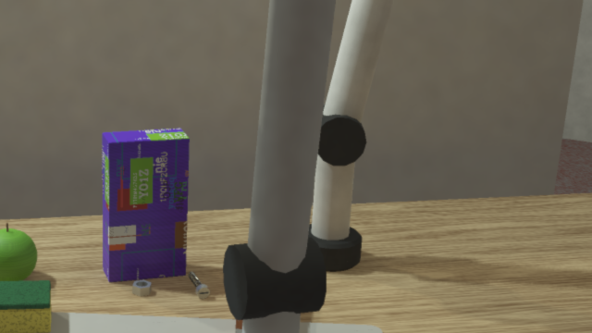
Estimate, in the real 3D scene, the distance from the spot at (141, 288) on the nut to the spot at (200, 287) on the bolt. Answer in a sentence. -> It's about 6 cm.
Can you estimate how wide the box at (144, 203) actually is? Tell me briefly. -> Something like 9 cm.
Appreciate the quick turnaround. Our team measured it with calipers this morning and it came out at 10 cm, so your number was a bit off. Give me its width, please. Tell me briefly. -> 10 cm
